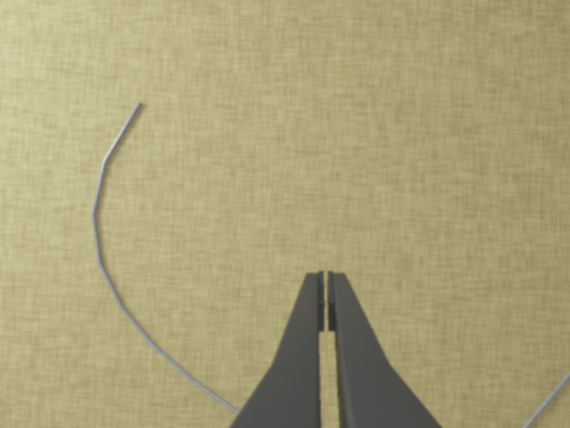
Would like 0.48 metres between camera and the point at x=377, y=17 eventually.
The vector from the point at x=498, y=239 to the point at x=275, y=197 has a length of 0.172 metres.
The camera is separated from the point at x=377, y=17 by 0.435 metres.
